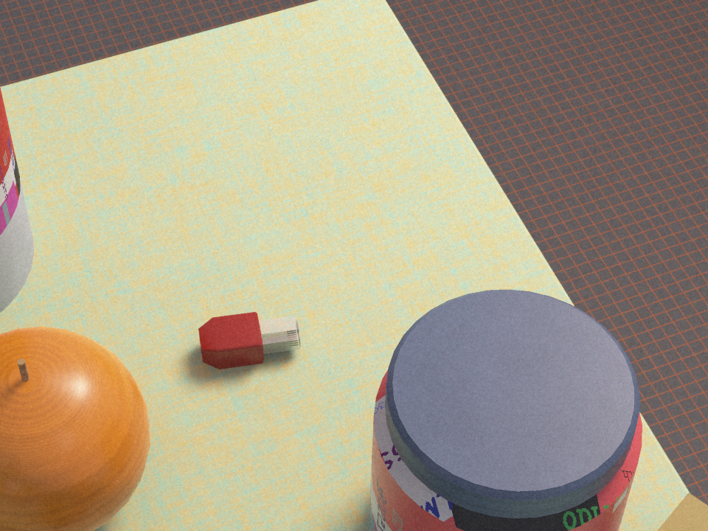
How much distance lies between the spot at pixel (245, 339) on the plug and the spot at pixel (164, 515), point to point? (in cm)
Approx. 7.7cm
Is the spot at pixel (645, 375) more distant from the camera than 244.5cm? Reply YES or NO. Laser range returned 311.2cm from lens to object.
YES
